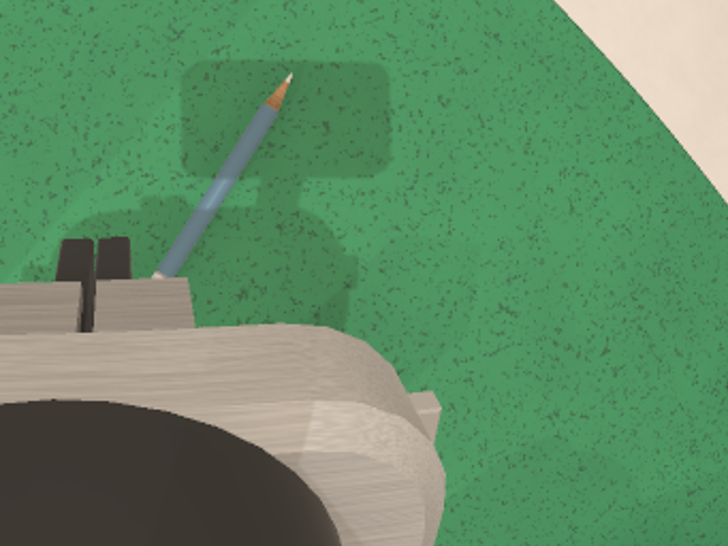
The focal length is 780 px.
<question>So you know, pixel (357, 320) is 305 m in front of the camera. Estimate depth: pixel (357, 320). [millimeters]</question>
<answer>About 305 mm, going by the photo. Is 305 m a typo?</answer>
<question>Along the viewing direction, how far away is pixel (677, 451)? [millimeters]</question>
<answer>347 mm</answer>
